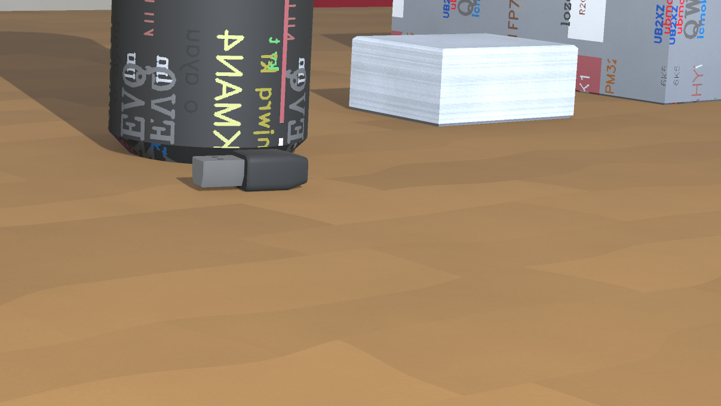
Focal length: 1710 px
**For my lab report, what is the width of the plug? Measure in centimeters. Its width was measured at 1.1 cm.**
The answer is 1.1 cm.

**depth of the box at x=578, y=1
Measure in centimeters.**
The camera is 73.3 cm from the box at x=578, y=1.

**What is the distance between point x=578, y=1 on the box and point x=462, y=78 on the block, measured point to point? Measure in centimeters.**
Straight line: 14.5 cm.

